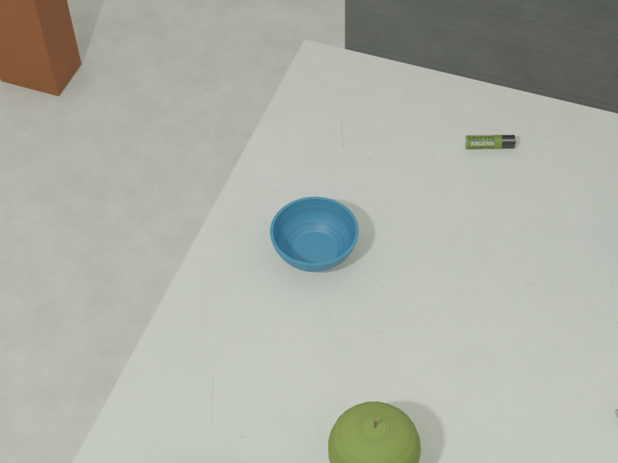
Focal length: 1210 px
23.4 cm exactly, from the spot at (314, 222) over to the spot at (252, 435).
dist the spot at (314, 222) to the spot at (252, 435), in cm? 23.4 cm
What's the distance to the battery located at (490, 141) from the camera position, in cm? ~122.9 cm
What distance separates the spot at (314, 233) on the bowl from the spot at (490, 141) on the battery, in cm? ~21 cm
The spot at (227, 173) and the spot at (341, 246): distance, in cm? ~113.9 cm
